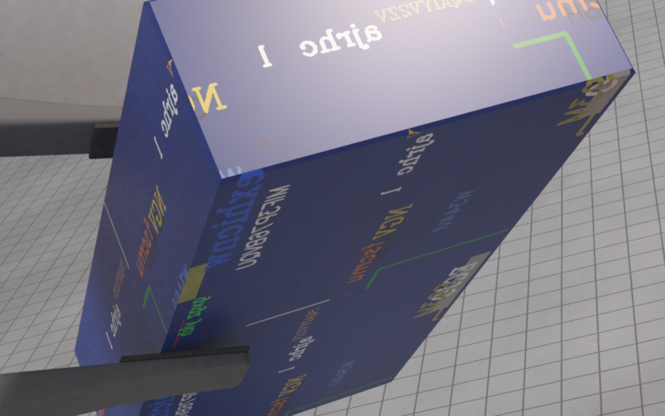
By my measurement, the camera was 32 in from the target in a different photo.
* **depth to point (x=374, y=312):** 14.9 in
